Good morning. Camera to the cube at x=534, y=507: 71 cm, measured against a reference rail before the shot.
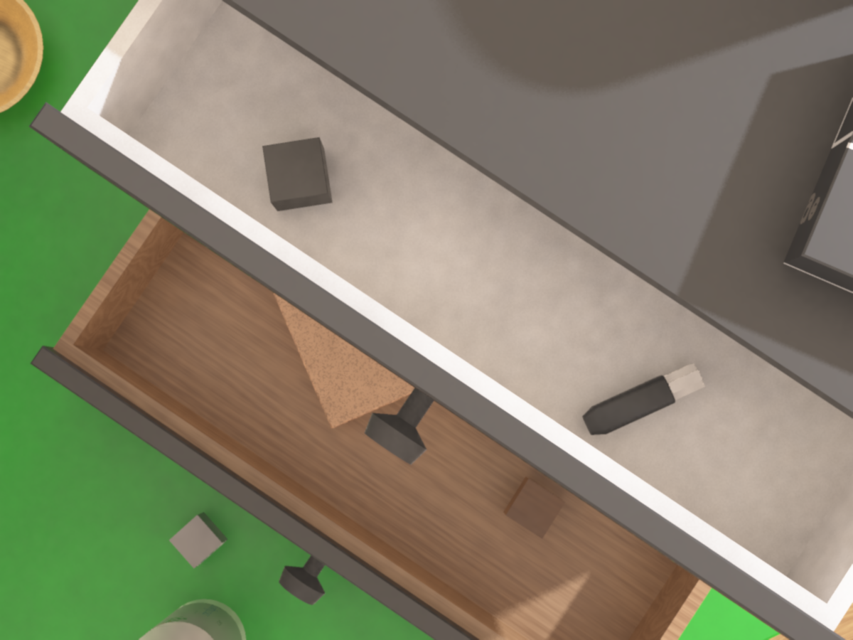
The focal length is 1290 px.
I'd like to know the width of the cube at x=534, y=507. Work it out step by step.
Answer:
Depth: about 71.0 cm (your figure)
Endpoints: (513, 494), (554, 520)
Apparent span = sqrt((554 - 513)^2 + (520 - 494)^2) = 49 px
Actual span = depth * apparent span / focal length = 71.0 * 49 / 1290 = 2.7 cm
